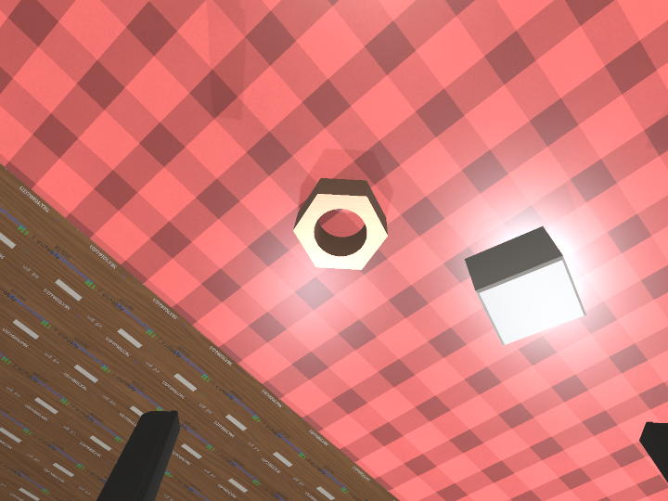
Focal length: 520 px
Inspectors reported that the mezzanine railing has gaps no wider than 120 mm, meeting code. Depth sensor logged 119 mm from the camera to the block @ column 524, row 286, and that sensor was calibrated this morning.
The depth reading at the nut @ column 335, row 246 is 129 mm.
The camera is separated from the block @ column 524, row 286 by 119 mm.
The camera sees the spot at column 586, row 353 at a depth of 147 mm.
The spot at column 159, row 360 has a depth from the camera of 808 mm.
